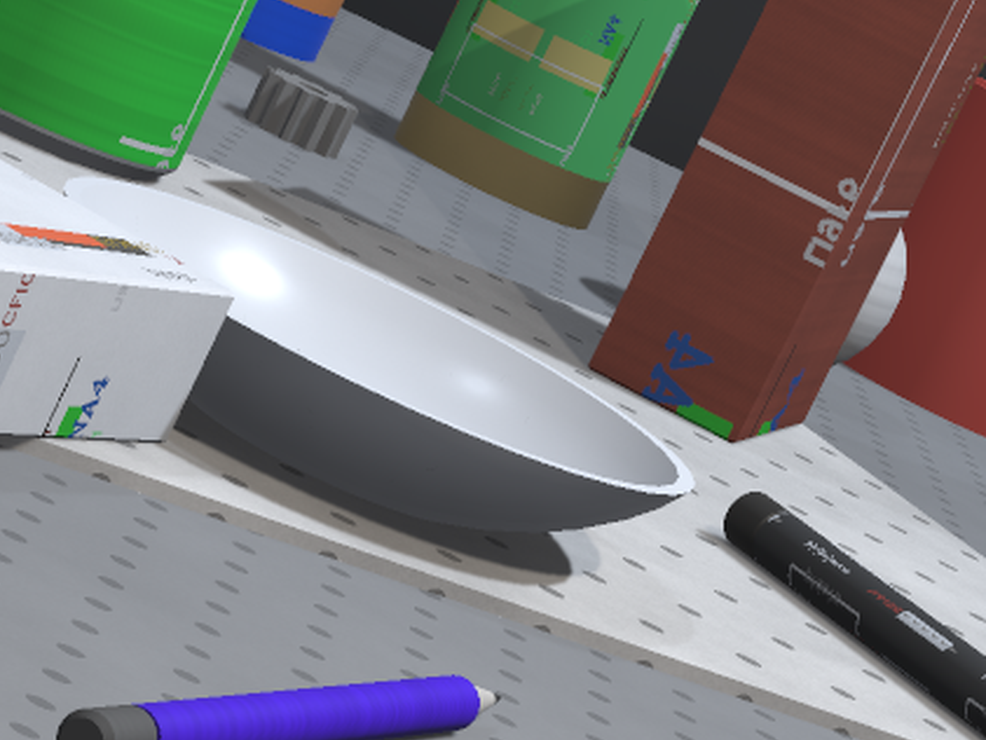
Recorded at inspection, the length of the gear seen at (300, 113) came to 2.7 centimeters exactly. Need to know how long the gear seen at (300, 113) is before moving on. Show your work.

Physical span ≈ 2.7 cm (from the question)
Answer: 2.7 cm
